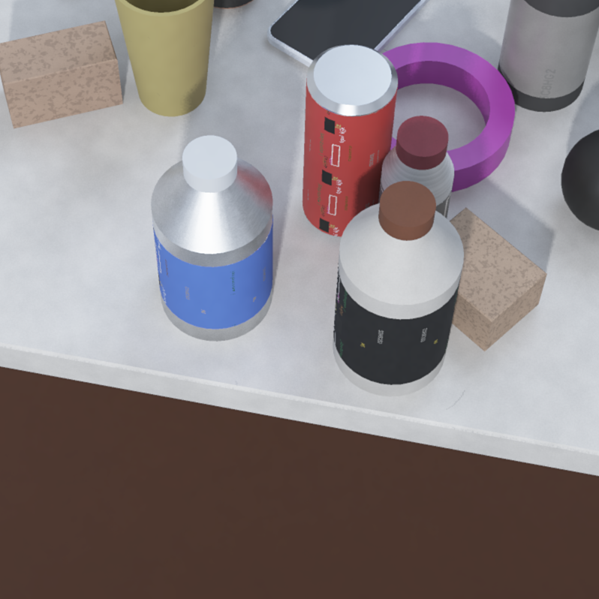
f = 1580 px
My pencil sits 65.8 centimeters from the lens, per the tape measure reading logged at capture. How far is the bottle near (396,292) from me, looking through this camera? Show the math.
Actual size: about 6.7 cm
Endpoints: (337, 283), (456, 293)
Size in pixels = sqrt((456 - 337)^2 + (293 - 283)^2) = 119 px
Depth = focal length * actual size / size in pixels = 1580 * 6.7 / 119 = 89.0 cm
